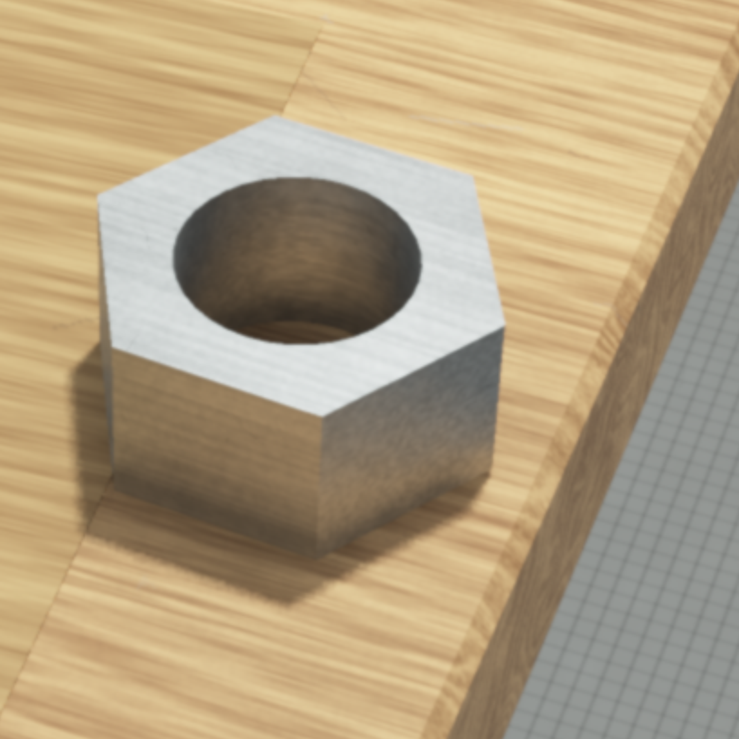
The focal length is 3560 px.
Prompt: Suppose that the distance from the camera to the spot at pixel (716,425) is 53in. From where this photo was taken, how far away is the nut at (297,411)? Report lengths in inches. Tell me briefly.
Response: The depth is 10.5in.

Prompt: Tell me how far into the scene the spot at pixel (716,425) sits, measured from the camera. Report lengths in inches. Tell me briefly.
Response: According to the information above, 53in.

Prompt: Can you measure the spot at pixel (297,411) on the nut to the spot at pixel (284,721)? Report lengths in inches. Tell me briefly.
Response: It comes to 0.9in.

